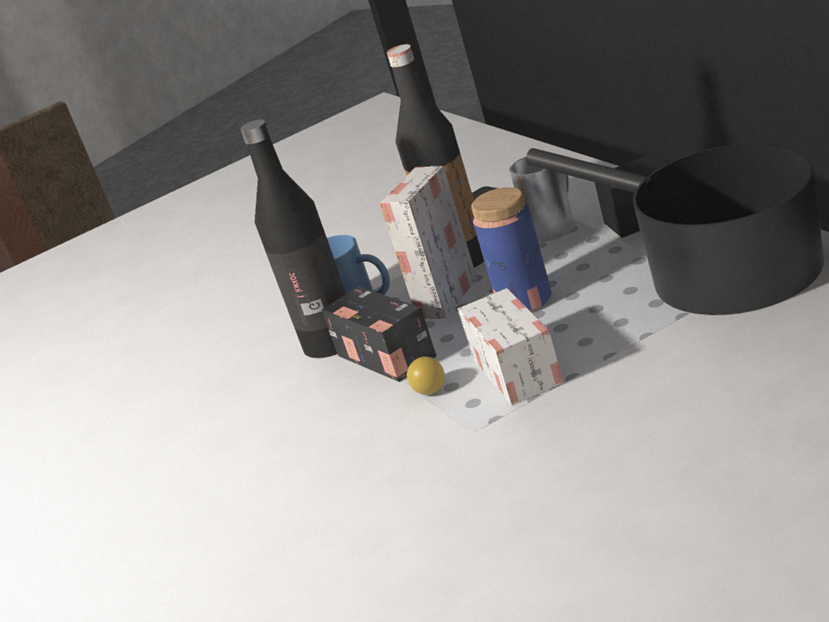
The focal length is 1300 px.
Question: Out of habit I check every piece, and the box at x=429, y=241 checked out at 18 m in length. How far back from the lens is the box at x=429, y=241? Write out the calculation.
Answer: 18 m can't be right, so I'll go by the picture.
Real span ≈ 17.8 cm
Edge pixels: (408, 175), (449, 312)
Span in the image = √((449 - 408)² + (312 - 175)²) = 143 px
Depth = focal length × real span / span in the image = 1300 × 17.8 / 143 = 161.8 cm
